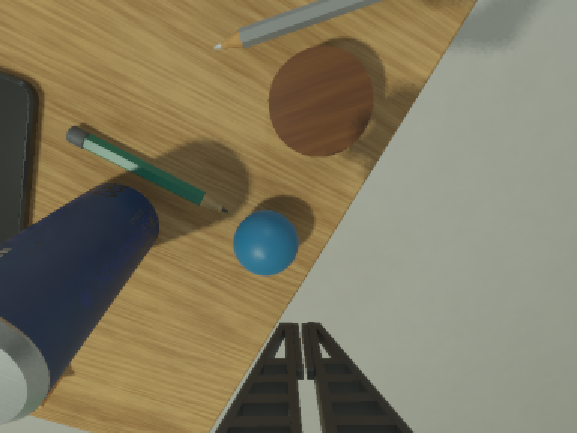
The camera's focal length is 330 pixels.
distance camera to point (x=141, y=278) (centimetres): 24
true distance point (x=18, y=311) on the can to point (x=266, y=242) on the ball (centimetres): 12
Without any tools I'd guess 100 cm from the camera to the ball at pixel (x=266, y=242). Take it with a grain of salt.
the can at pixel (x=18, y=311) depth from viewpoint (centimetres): 10
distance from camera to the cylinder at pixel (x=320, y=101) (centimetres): 18
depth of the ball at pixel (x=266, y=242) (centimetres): 19
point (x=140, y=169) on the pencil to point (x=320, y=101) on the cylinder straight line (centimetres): 11
